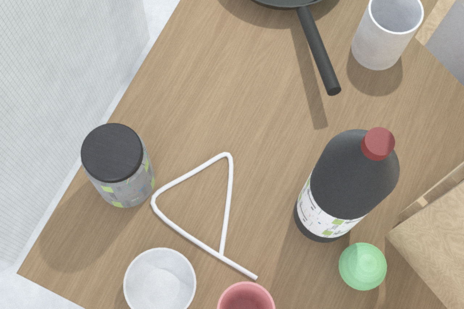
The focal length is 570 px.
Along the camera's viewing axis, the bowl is 80.6 centimetres out.
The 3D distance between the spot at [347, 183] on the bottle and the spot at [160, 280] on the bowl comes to 33.8 centimetres.
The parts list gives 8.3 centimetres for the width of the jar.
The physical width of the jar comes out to 8.3 centimetres.
